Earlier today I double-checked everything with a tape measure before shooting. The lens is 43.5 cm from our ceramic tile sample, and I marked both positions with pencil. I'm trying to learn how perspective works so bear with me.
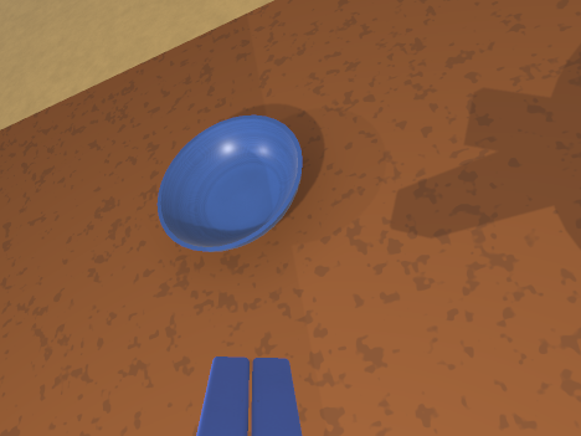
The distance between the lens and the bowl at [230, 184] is 38 cm.
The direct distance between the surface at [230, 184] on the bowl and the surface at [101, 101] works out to 21.3 cm.
